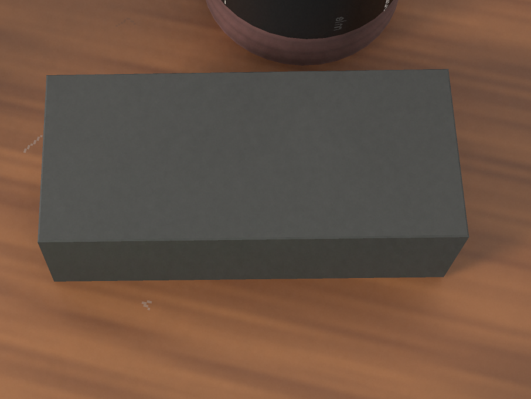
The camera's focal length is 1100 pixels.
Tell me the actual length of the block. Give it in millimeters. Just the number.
100
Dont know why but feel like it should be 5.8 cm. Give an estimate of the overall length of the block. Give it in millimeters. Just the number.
100
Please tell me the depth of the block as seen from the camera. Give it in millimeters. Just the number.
262
